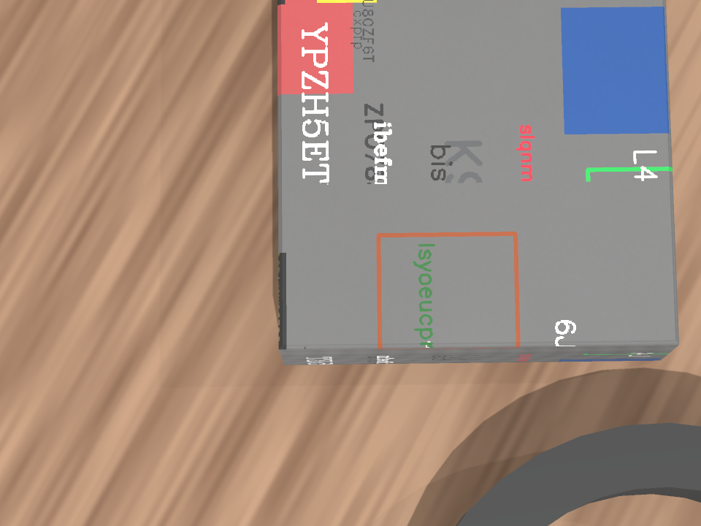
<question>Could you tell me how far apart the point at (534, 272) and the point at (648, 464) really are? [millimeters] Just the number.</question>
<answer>43</answer>
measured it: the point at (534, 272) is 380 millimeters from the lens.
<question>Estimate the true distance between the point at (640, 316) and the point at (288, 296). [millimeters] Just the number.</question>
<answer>67</answer>
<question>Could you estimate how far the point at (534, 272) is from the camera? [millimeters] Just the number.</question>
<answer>380</answer>
